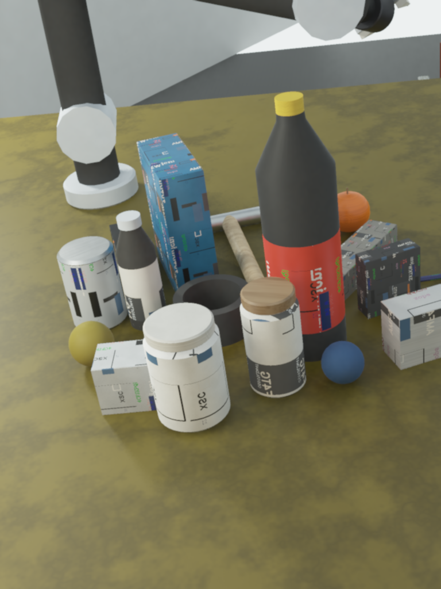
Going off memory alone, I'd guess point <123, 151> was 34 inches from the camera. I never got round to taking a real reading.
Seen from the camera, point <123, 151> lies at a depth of 67 inches.
